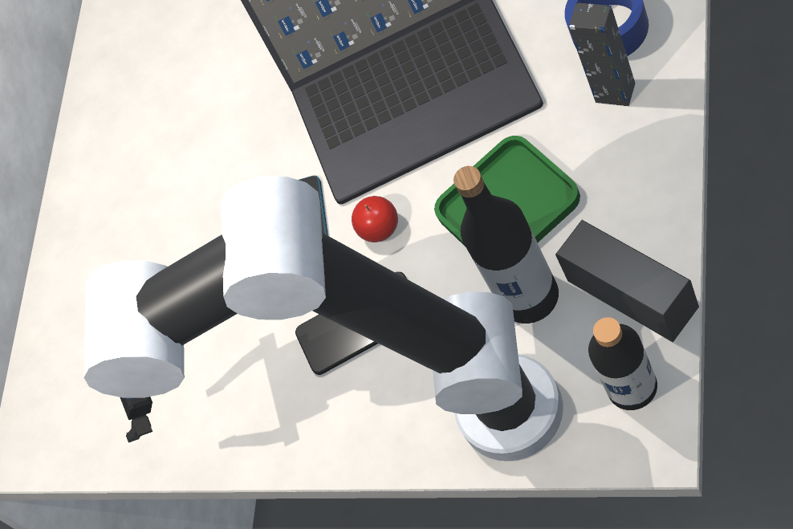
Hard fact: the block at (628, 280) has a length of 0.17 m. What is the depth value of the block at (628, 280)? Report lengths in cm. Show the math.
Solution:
True size = 17.0 cm (given)
Endpoints: (564, 243), (691, 316)
Apparent size = √((691 − 564)² + (316 − 243)²) = 146 px
Focal length ≈ 1640 px
Distance = focal length × true size / apparent size = 1640 × 17.0 / 146 = 191.0 cm
